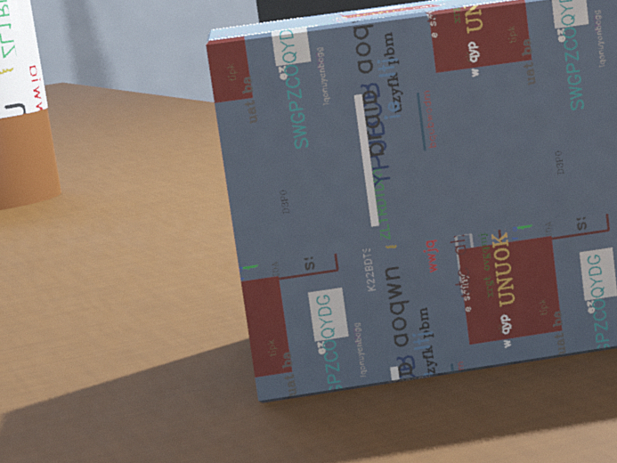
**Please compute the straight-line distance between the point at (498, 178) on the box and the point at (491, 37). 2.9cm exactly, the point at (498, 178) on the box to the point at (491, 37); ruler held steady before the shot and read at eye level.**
2.9cm

